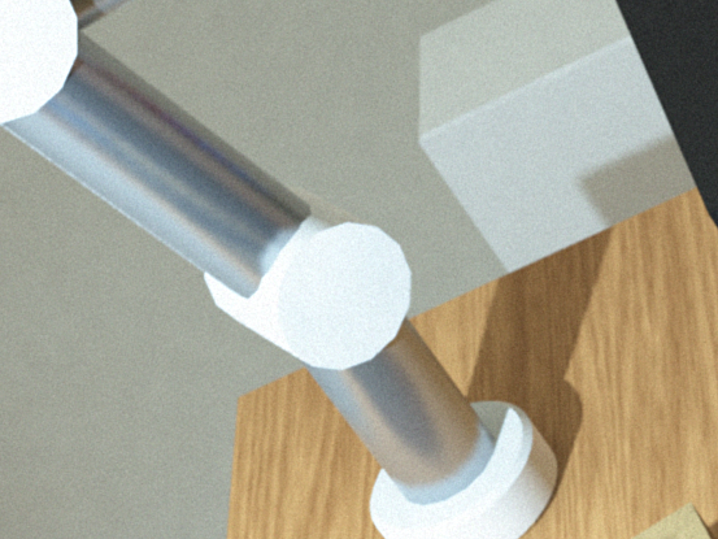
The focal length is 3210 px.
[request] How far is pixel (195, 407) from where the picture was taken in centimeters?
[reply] approximately 327.8 centimetres
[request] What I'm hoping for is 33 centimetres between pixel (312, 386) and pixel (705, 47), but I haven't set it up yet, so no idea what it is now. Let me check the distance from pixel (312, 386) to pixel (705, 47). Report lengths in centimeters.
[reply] approximately 89.1 centimetres
